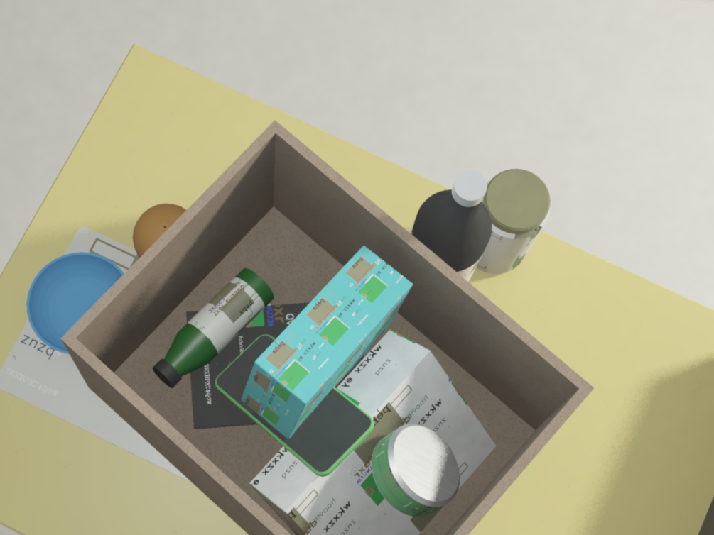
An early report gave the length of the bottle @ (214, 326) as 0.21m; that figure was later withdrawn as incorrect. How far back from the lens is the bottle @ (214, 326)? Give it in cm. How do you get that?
True span ≈ 14.9 cm
Opposite edges: (161, 380), (262, 279)
Apparent span = sqrt((262 - 161)^2 + (380 - 279)^2) = 143 px
Focal length ≈ 1390 px
Depth = focal length * true span / apparent span = 1390 * 14.9 / 143 = 144.8 cm
